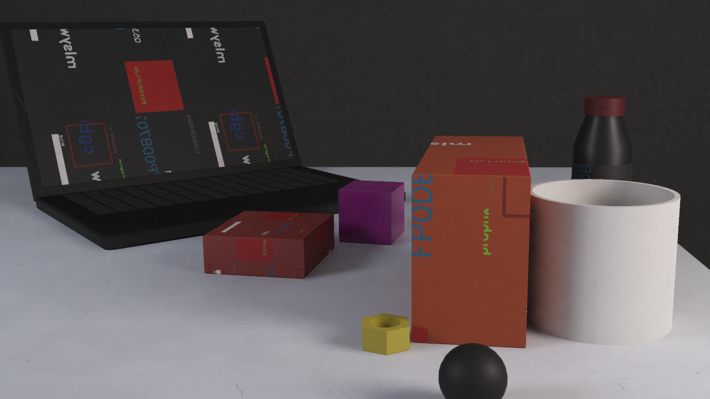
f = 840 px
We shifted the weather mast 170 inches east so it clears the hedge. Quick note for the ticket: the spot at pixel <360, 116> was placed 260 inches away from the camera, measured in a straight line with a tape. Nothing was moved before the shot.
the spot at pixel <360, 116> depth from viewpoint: 260 inches.
